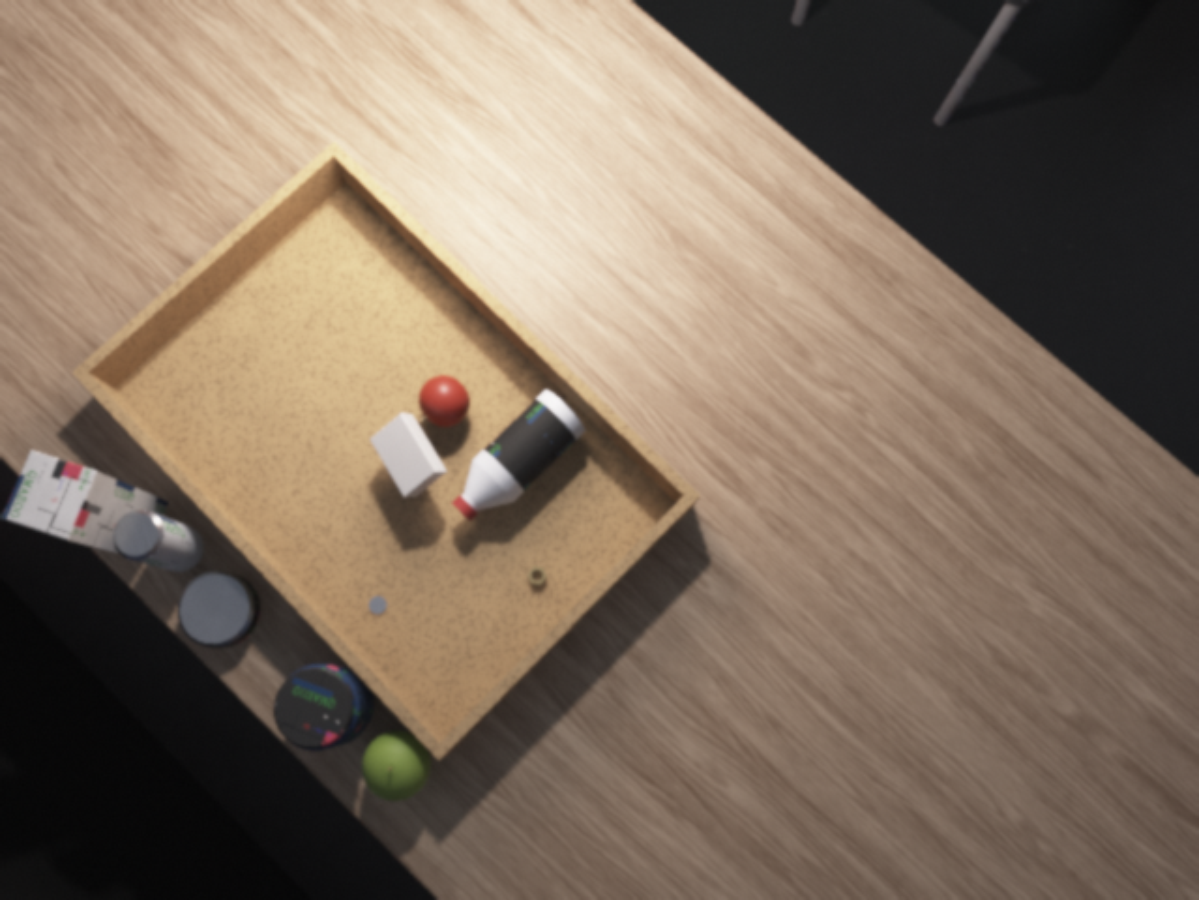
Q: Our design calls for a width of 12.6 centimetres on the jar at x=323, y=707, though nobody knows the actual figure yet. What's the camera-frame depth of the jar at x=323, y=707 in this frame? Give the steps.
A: True size: about 10.8 cm
Edge pixels: (274, 706), (373, 706)
Apparent size = 373 - 274 = 99 px
Focal length: about 1110 px
Depth = focal length * true size / apparent size = 1110 * 10.8 / 99 = 121.1 cm
